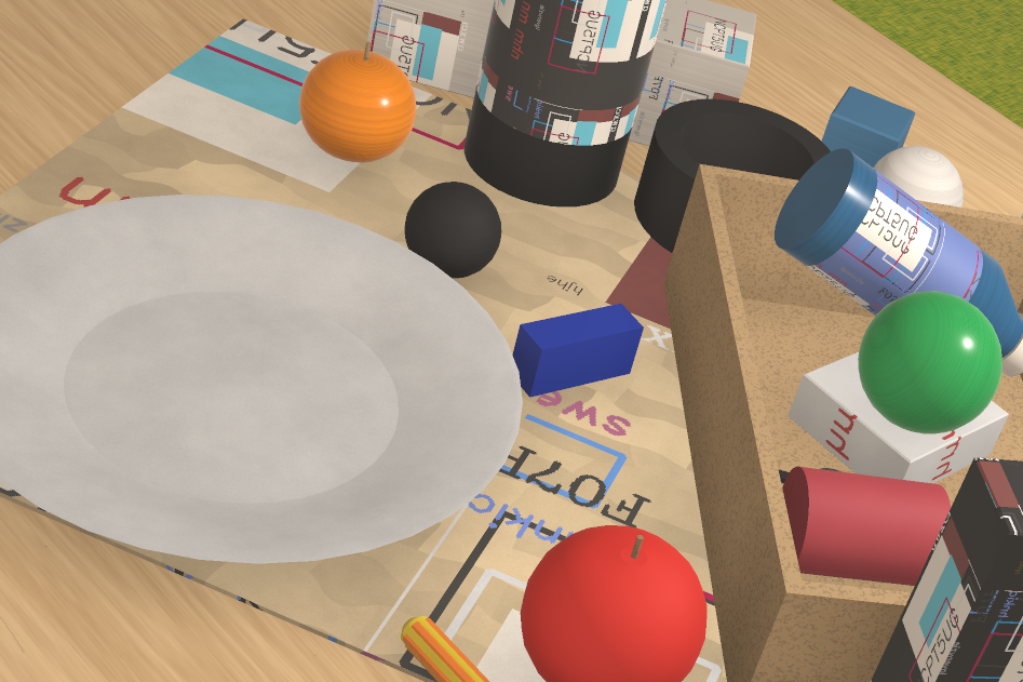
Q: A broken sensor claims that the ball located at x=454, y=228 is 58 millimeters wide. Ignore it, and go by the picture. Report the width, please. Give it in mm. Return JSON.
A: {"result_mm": 47}
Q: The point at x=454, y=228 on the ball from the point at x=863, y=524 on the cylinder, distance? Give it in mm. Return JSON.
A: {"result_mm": 254}
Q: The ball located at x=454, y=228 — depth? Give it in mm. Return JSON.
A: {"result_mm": 882}
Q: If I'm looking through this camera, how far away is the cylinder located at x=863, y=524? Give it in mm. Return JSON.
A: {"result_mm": 780}
